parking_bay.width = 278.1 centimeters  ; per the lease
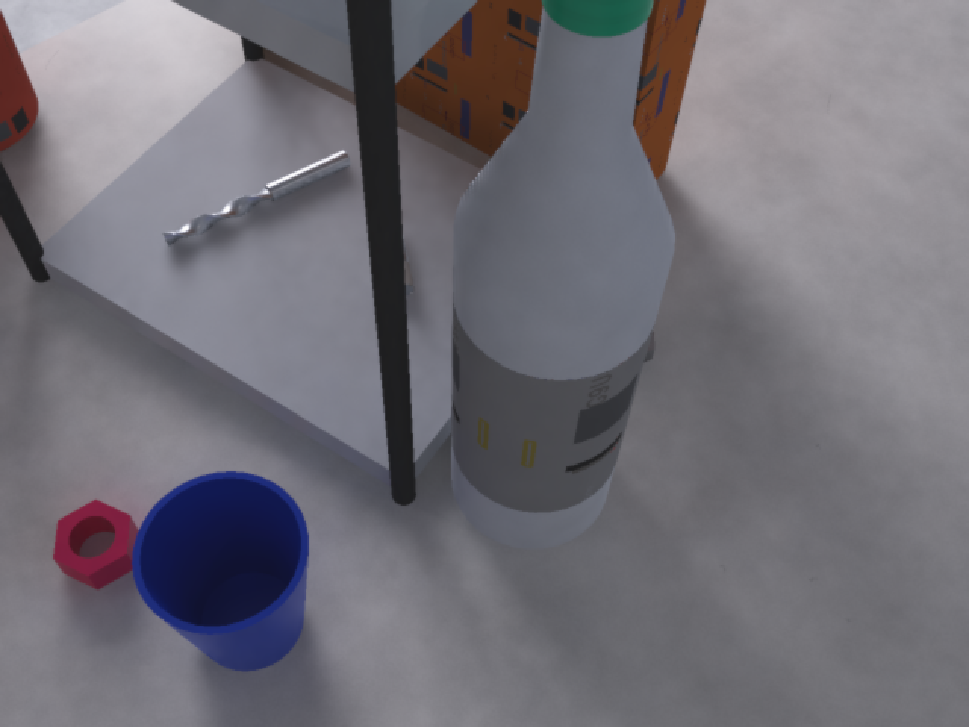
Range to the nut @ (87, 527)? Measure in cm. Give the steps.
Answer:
True size ≈ 3.6 cm
Edge pixels: (59, 565), (134, 523)
Size in pixels = √((134 - 59)² + (565 - 523)²) = 86 px
Focal length ≈ 1130 px
Distance = focal length · true size / size in pixels = 1130 · 3.6 / 86 = 47.3 cm
